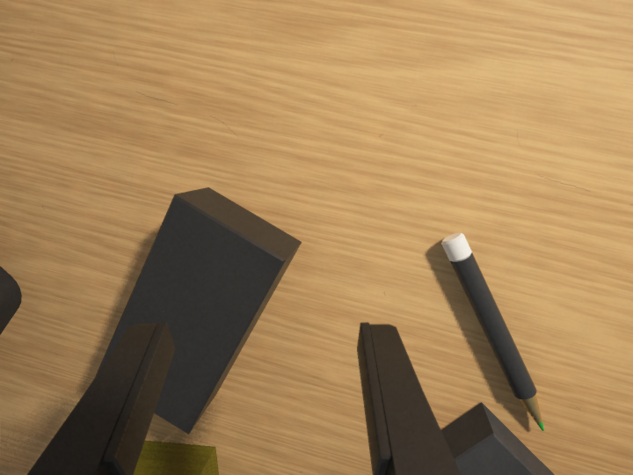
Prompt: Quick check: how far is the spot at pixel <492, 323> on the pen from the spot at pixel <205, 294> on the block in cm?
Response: 12.5 centimetres

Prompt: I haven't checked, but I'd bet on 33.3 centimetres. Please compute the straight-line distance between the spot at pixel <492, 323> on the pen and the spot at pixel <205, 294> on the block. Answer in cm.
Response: 12.5 centimetres

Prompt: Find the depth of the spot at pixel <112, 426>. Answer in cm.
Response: 7.4 centimetres

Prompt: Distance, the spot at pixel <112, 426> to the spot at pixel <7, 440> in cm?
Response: 25.4 centimetres

